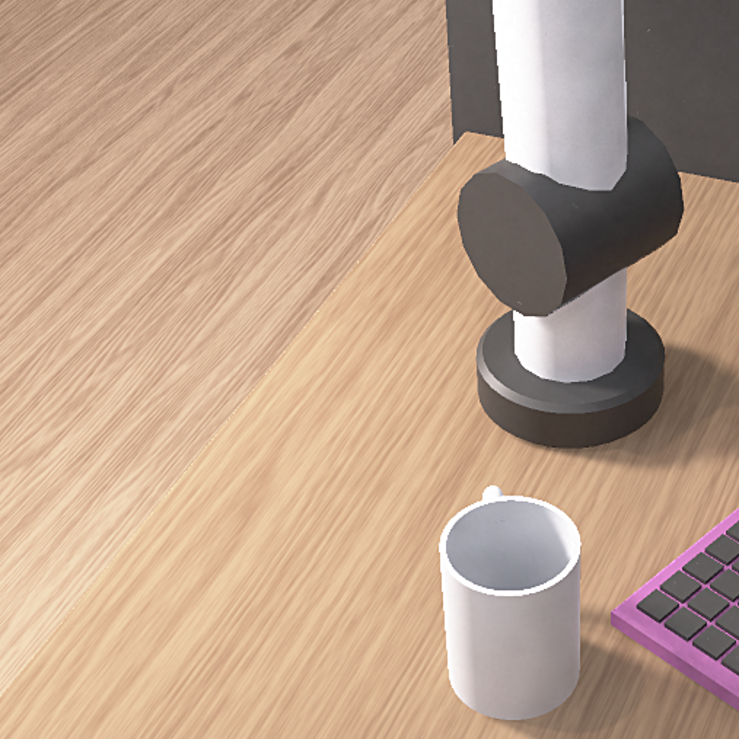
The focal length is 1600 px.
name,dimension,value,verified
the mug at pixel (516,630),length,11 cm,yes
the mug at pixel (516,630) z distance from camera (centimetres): 75
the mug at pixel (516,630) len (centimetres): 11
